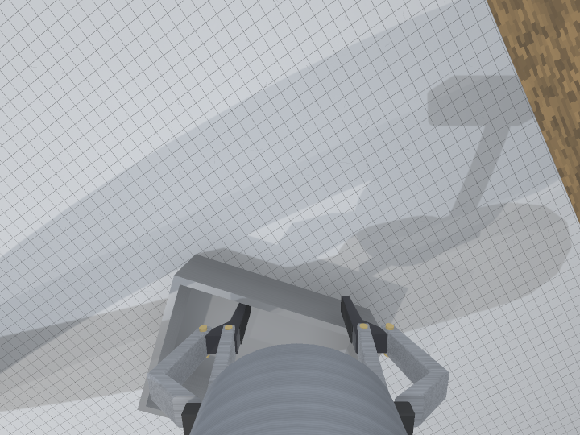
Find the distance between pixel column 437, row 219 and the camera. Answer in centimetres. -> ~19.9 centimetres
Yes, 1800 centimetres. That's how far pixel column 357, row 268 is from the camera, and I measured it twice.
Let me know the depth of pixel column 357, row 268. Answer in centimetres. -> I think there's been a mix-up: it looks like 20.7 centimetres, not 1800 centimetres.
